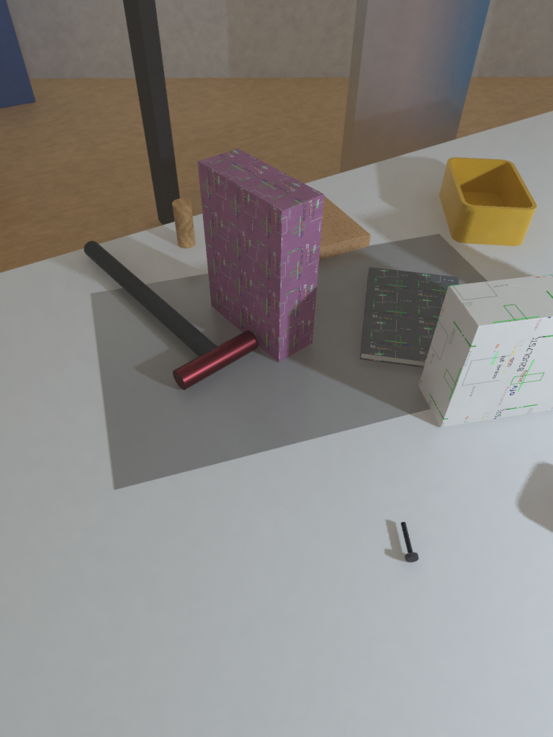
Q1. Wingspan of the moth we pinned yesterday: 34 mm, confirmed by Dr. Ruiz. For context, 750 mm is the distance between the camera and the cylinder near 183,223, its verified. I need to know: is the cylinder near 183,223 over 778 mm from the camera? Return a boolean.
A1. false

